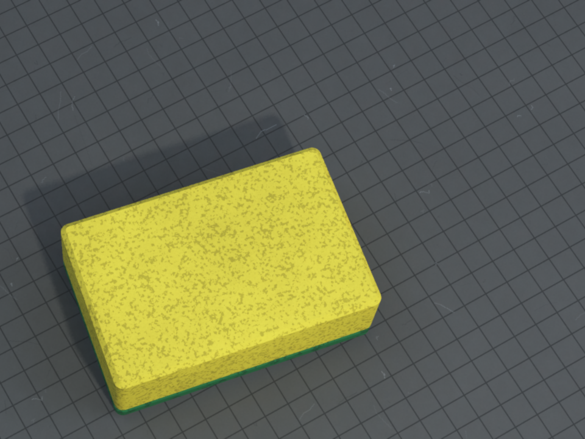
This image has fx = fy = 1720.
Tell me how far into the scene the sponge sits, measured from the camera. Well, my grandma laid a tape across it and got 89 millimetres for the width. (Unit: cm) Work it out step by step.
Actual size = 8.9 cm (from the question)
Edges: (190, 185), (252, 371)
Apparent size = √((252 − 190)² + (371 − 185)²) = 196 px
Depth = focal length × actual size ÷ apparent size = 1720 × 8.9 ÷ 196 = 78.1 cm
